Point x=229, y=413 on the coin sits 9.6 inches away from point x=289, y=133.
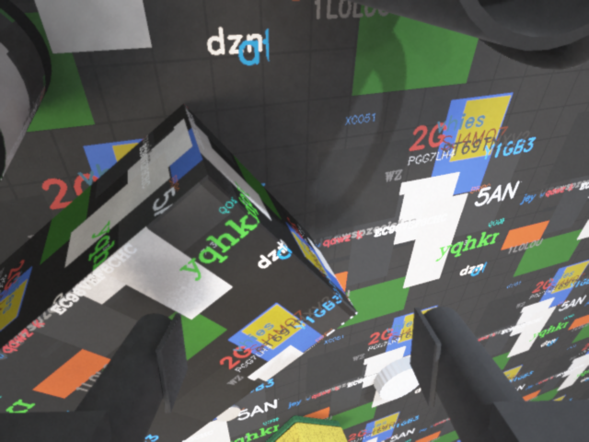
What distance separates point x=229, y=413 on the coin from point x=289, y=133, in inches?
It comes to 9.6 inches.

